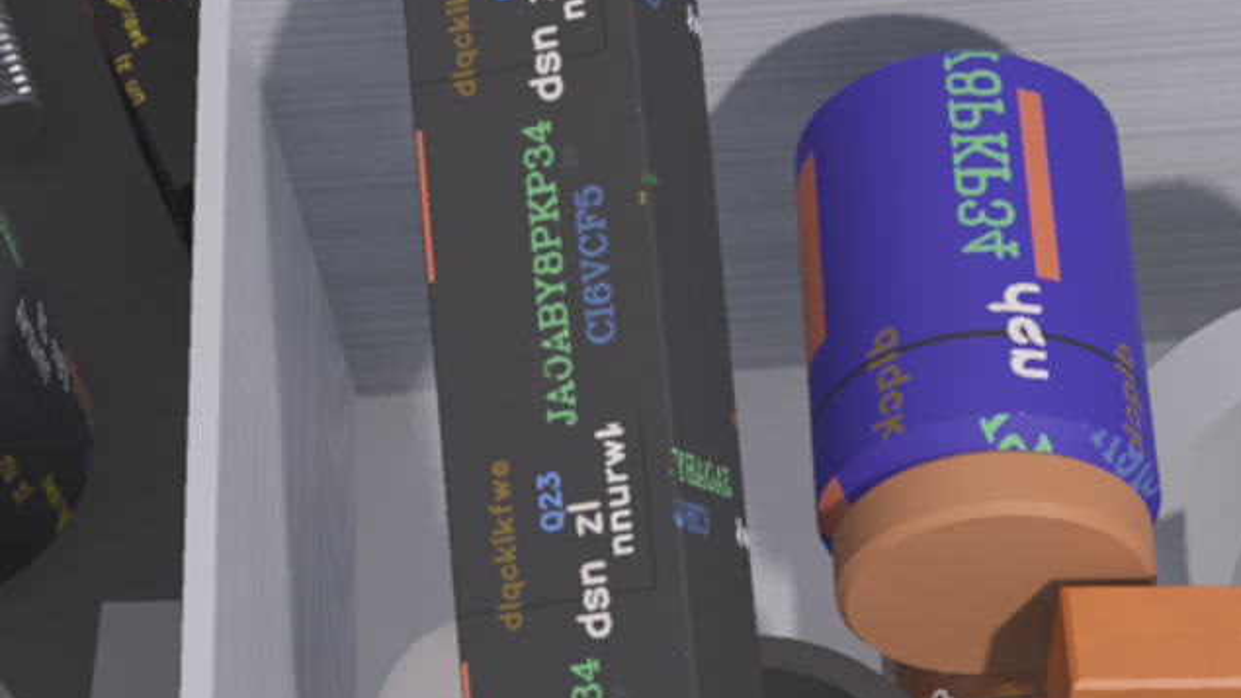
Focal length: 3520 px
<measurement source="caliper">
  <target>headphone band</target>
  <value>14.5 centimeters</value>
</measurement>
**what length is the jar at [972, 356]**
Around 12.7 centimeters.

